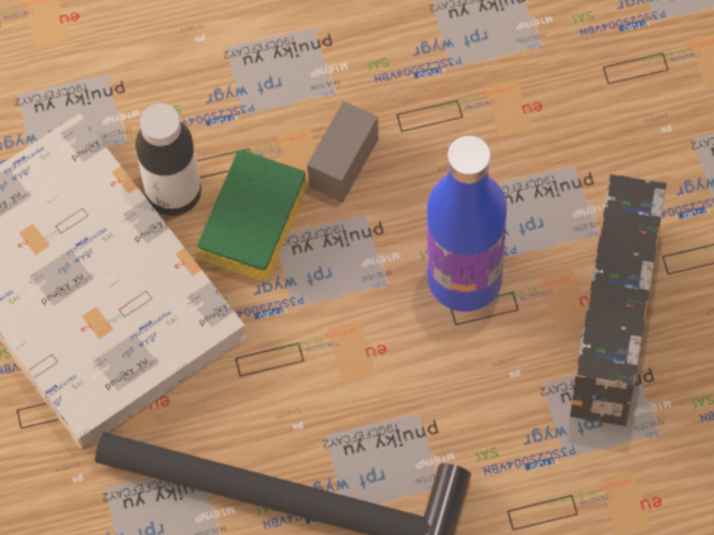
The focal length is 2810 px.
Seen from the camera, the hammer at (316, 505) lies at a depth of 2.14 m.
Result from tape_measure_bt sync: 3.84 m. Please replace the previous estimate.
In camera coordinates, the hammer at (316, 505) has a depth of 3.84 m.
